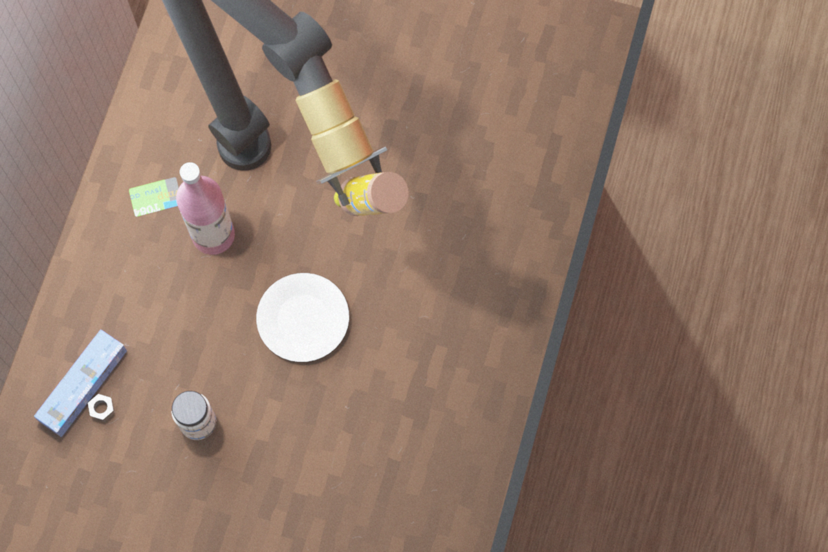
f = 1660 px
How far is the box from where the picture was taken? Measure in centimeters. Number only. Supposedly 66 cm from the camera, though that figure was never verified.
280

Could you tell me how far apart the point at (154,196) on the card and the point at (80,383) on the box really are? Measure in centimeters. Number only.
37

